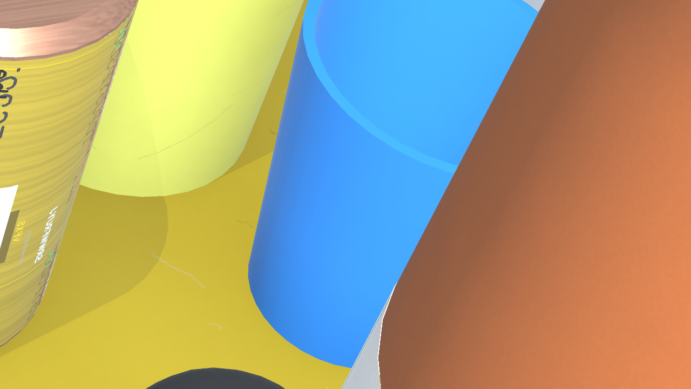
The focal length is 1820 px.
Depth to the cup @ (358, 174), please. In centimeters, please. Approximately 42.2cm
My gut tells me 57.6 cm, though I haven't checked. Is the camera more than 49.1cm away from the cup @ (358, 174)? No
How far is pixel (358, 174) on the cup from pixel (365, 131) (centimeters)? Approximately 1.4cm
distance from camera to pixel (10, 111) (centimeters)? Approximately 37.2cm
